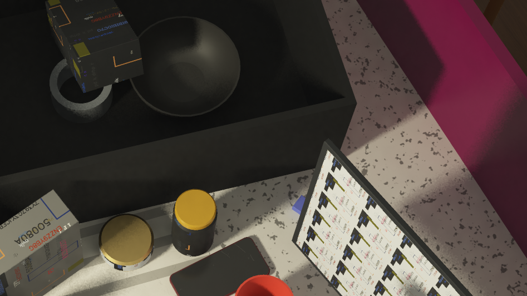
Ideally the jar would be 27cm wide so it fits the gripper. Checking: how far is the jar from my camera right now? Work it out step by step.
True size ≈ 6.4 cm
Opposite edges: (172, 220), (215, 225)
Apparent size = √((215 − 172)² + (225 − 220)²) = 43 px
Focal length ≈ 1280 px
Depth = focal length × true size / apparent size = 1280 × 6.4 / 43 = 190.5 cm
